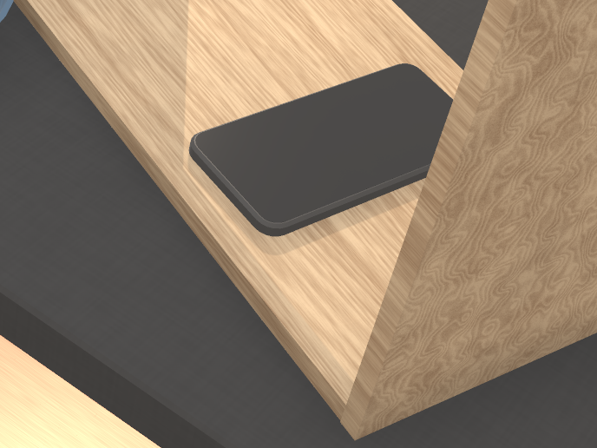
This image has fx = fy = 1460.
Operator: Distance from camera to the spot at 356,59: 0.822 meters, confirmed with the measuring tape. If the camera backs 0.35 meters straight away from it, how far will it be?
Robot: 1.172 meters
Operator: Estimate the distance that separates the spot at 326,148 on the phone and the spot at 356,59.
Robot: 0.093 meters
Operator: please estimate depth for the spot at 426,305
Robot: 0.593 meters
